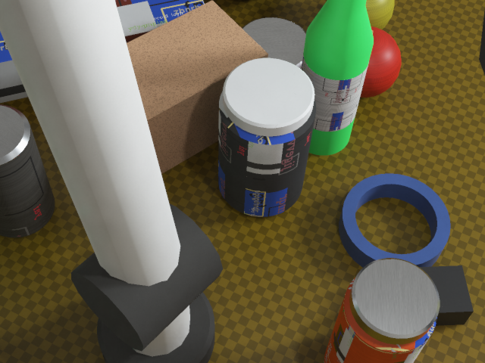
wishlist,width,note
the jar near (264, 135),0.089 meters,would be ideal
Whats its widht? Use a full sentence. The true width of the jar near (264, 135) is 0.08 meters.
